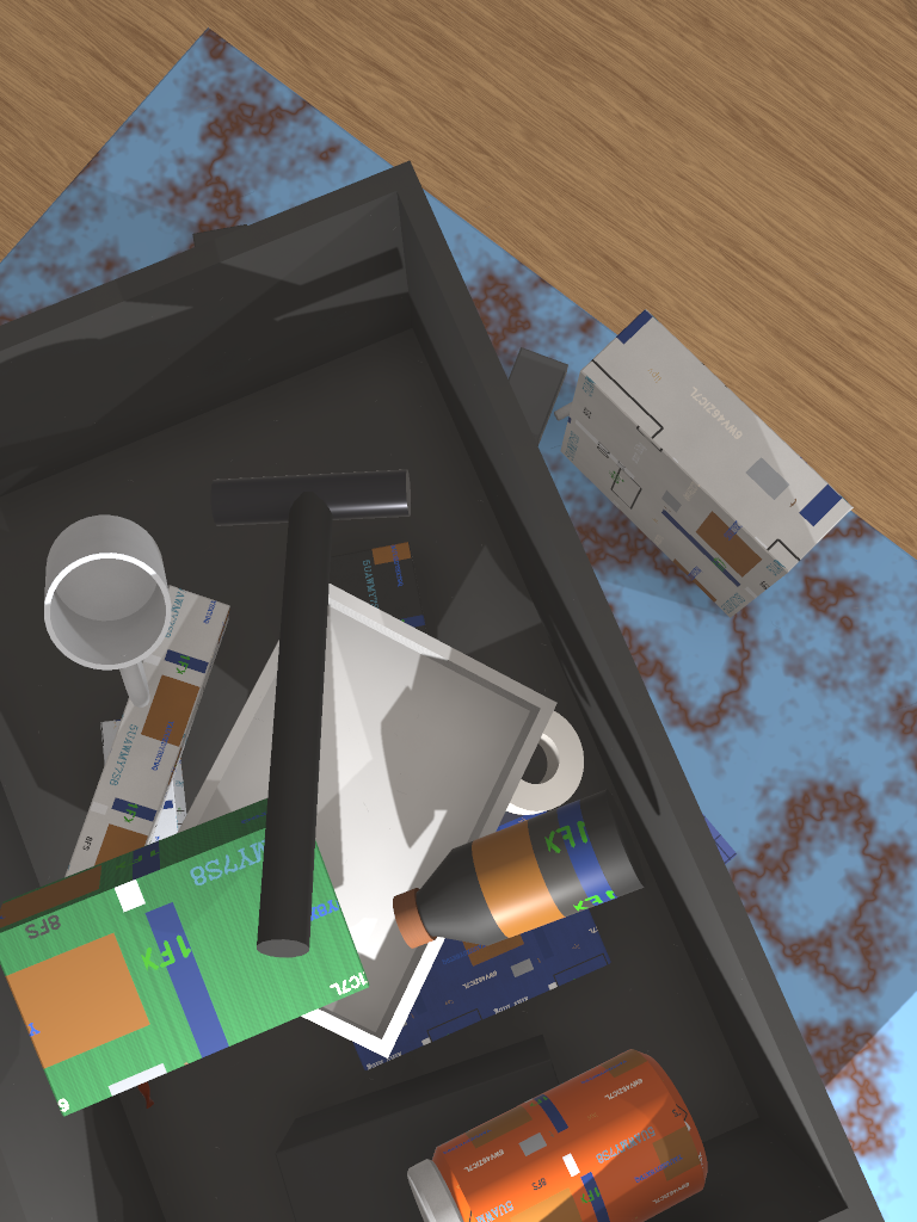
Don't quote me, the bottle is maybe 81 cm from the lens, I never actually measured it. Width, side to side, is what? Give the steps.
Distance: about 75.7 cm
Opposite edges: (495, 832), (532, 928)
Size in the image = sqrt((532 - 495)^2 + (928 - 832)^2) = 103 px
Focal length: about 1420 px
True size = distance * size in the image / focal length = 75.7 * 103 / 1420 = 5.5 cm
